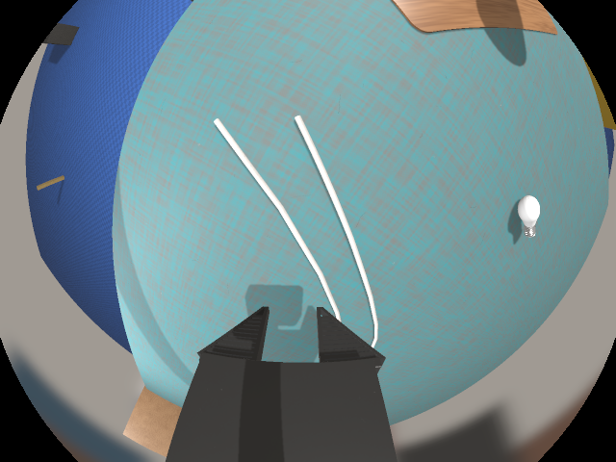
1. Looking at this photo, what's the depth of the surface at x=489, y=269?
~14.3 cm.
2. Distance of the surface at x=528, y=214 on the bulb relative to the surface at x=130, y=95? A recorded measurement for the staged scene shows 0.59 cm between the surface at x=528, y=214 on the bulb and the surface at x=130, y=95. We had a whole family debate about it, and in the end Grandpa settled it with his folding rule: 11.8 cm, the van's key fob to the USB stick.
About 164.3 cm, going by the photo. Is 0.59 cm a typo?
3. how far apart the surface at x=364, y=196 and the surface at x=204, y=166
~10.4 cm.
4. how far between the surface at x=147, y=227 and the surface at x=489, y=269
~32.1 cm.
